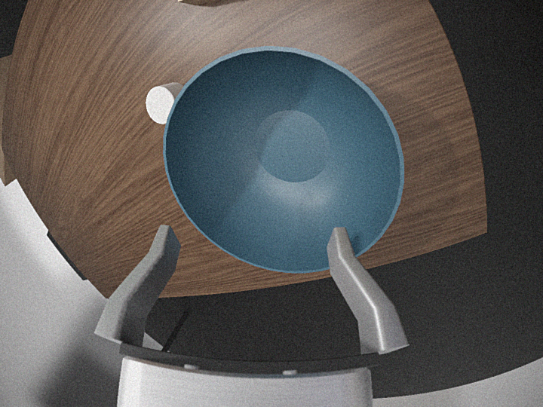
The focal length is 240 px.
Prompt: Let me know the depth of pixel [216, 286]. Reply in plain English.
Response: Pixel [216, 286] sits about 441 mm away.

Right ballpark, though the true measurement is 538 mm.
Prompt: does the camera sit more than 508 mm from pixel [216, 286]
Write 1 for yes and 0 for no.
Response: 1

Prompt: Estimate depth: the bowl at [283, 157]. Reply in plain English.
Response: The camera is 312 mm from the bowl at [283, 157].

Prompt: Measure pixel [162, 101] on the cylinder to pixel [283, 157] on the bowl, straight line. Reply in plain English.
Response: I get 177 mm.

